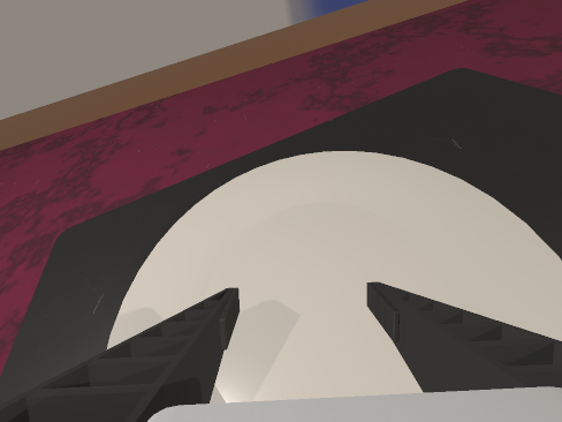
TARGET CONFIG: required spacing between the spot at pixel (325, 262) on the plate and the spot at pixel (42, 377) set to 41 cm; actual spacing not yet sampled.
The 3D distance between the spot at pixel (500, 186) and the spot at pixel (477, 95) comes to 14.6 cm.
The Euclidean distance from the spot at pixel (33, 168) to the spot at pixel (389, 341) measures 57.7 cm.
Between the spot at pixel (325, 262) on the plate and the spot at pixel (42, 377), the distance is 20.9 cm.
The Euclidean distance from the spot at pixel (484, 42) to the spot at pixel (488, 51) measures 3.6 cm.
